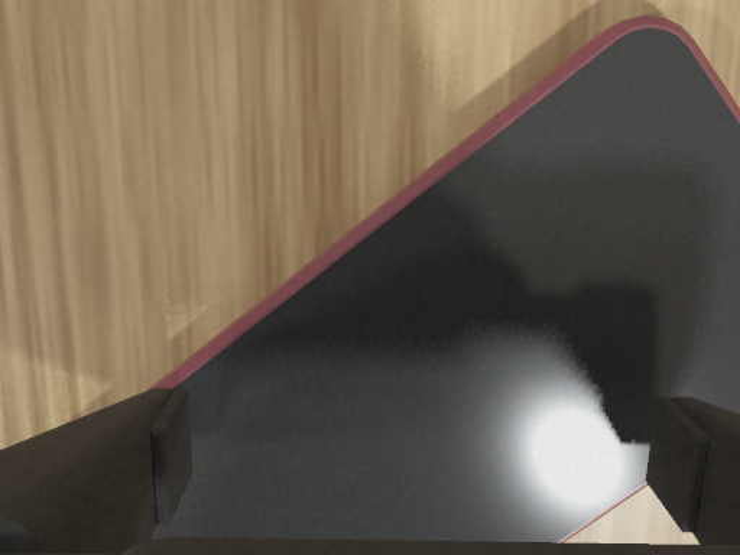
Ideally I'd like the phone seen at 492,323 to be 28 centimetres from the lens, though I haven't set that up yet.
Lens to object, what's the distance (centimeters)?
12 cm, roughly.
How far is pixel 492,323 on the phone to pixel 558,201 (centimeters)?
Straight line: 2.3 cm.
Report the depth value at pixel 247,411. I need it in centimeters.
Estimated at 12.3 cm.
